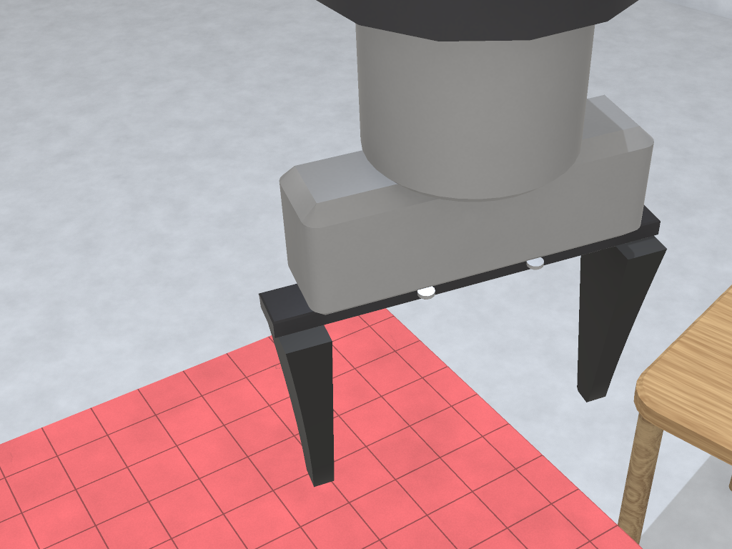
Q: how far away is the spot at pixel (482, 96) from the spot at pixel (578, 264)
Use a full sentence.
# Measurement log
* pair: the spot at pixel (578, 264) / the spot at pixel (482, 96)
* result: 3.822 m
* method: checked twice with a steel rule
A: In the real scene, the spot at pixel (578, 264) and the spot at pixel (482, 96) are separated by 3.822 m, point to point.
